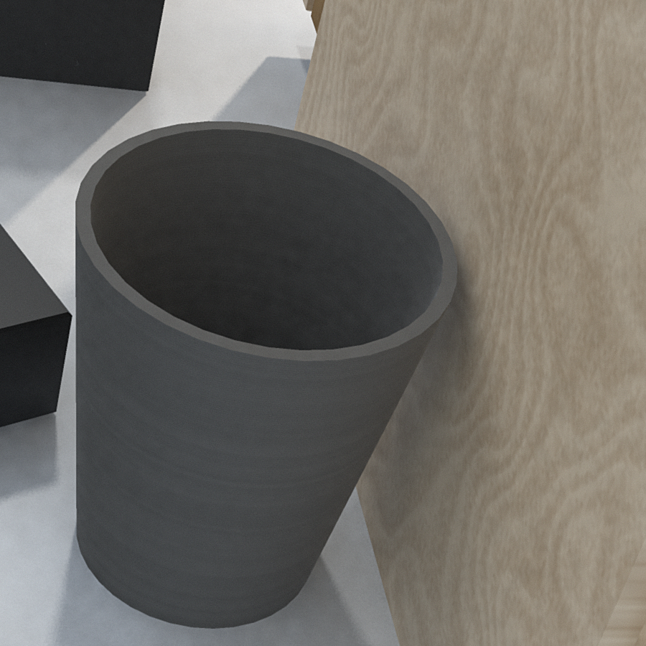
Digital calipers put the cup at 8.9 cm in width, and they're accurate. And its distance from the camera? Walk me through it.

Actual size = 8.9 cm (as stated)
Endpoints: (76, 375), (412, 375)
Apparent size = 412 - 76 = 336 px
Focal length ≈ 1960 px
Depth = focal length * actual size / apparent size = 1960 * 8.9 / 336 = 51.9 cm
